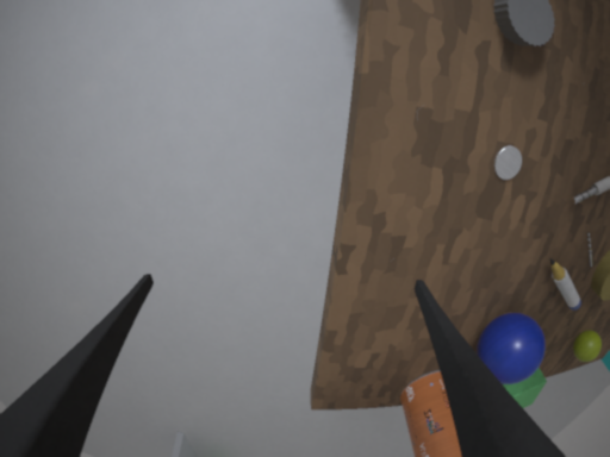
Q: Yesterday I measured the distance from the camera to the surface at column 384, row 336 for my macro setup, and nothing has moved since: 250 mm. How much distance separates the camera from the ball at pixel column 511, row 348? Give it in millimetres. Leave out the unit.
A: 200
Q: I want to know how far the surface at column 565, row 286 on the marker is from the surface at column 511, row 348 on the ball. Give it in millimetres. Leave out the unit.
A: 89
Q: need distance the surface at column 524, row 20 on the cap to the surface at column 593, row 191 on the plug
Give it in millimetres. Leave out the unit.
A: 155
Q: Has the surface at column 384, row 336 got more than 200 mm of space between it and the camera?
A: Yes
